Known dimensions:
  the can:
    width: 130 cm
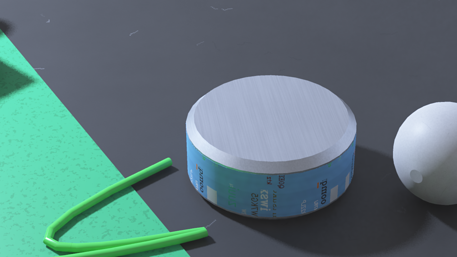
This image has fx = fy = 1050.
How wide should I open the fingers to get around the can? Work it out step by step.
130 cm can't be right, so I'll go by the picture.
Distance ≈ 51.3 cm
Edge pixels: (186, 147), (355, 147)
Span in pixels = 355 - 186 = 169 px
Physical span = distance · span in pixels / focal length = 51.3 · 169 / 1050 = 8.3 cm
